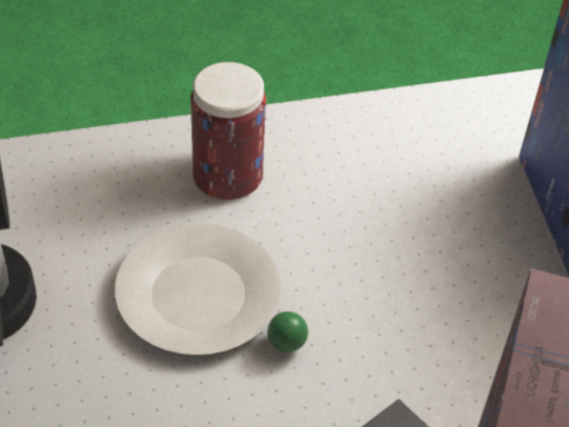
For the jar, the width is 0.08 m.
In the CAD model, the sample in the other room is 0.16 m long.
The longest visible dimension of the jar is 0.16 m.
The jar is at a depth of 1.22 m.
